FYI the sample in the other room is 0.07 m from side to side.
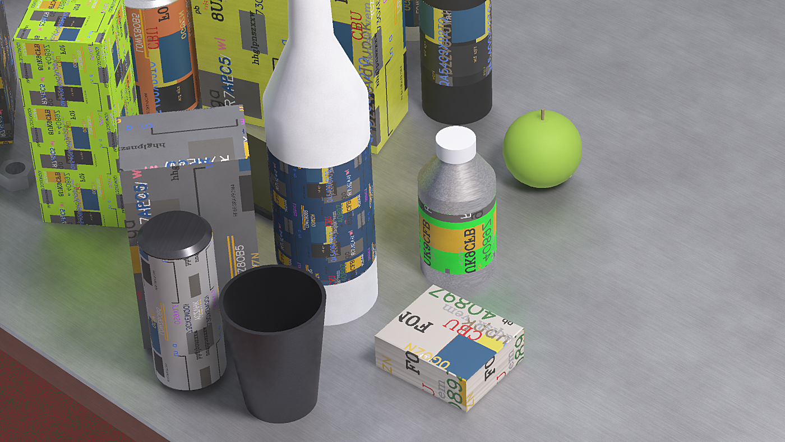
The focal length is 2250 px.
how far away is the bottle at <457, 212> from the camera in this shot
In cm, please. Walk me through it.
Real size ≈ 5.8 cm
Opposite edges: (418, 208), (496, 206)
Size in pixels = sqrt((496 - 418)^2 + (208 - 206)^2) = 78 px
Depth = focal length * real size / size in pixels = 2250 * 5.8 / 78 = 167.3 cm
